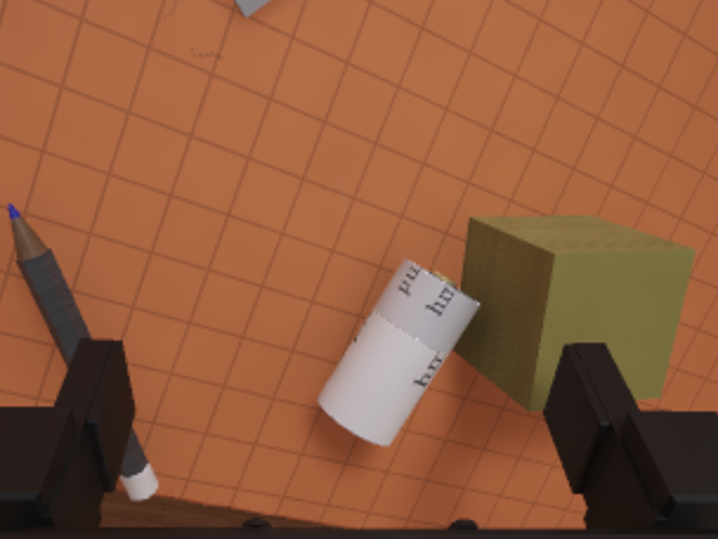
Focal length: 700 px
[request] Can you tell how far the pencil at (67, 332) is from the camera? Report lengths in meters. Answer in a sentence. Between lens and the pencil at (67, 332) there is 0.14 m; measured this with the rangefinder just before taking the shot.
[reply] The distance from the camera to the pencil at (67, 332) is 0.14 m.
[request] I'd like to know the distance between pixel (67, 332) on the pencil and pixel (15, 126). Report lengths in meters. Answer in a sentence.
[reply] Going straight from pixel (67, 332) on the pencil to pixel (15, 126) covers 0.042 m.
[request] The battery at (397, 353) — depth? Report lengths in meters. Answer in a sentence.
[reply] The camera is separated from the battery at (397, 353) by 0.155 m.
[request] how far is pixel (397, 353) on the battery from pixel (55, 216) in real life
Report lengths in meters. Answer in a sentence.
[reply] Taking depth into account, pixel (397, 353) on the battery and pixel (55, 216) are 0.078 m apart.
